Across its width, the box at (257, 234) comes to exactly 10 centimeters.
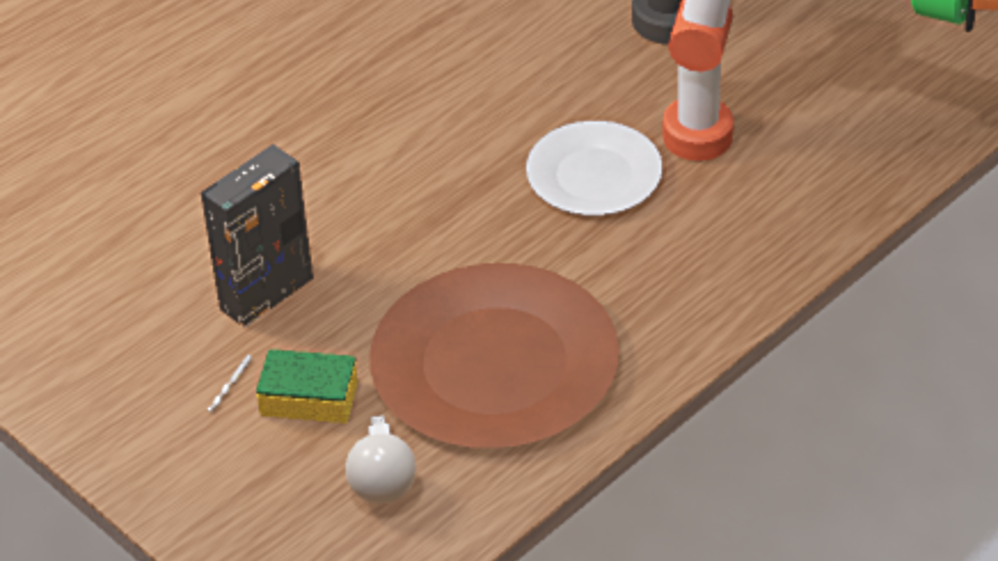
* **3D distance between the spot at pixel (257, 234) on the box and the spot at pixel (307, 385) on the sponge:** 16 centimeters
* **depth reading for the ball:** 219 centimeters
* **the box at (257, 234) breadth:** 10 centimeters
